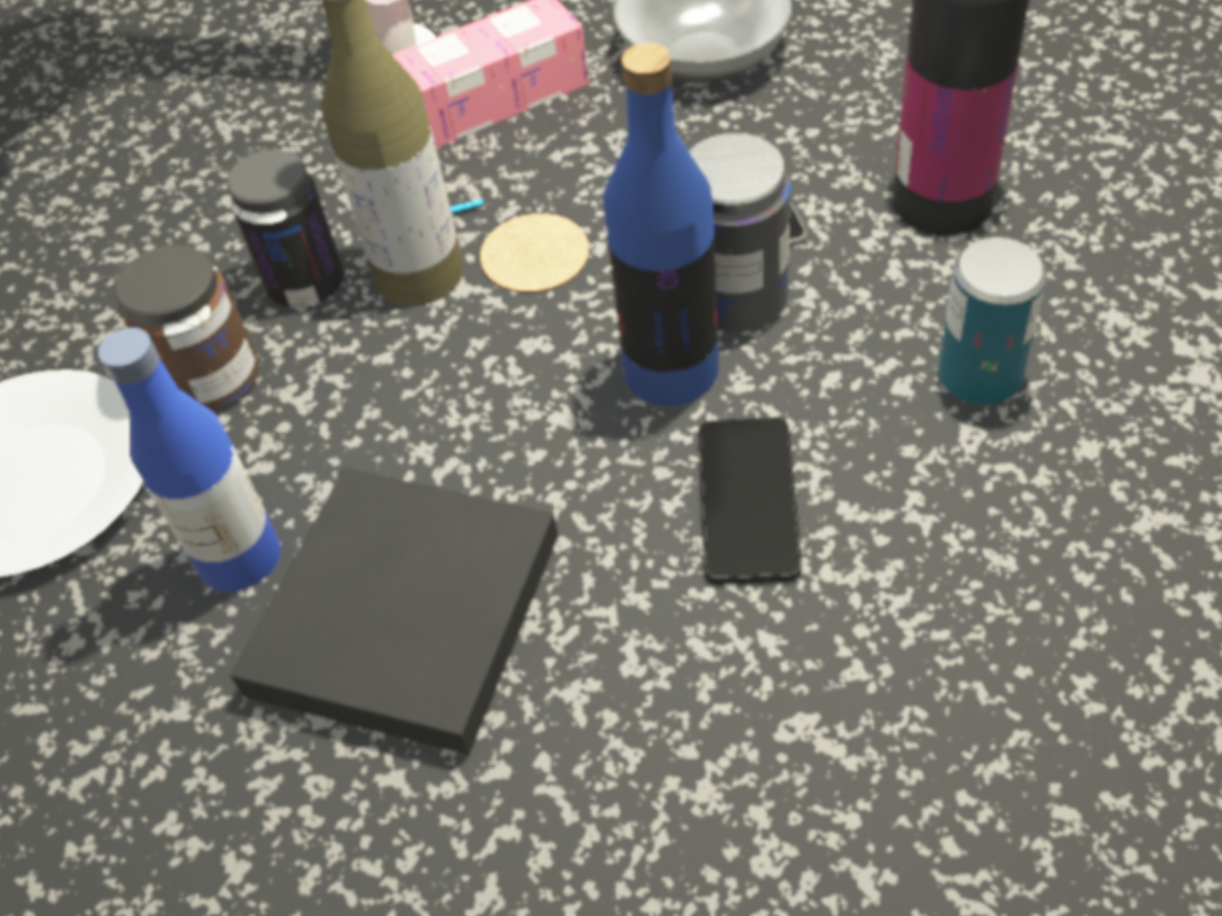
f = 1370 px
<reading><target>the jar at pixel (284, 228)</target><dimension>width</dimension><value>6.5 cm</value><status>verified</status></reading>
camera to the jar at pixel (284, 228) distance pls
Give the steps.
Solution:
Actual size = 6.5 cm (given)
Opposite edges: (246, 242), (325, 214)
Size in pixels = √((325 - 246)² + (242 - 214)²) = 84 px
Depth = focal length × actual size / size in pixels = 1370 × 6.5 / 84 = 106.0 cm
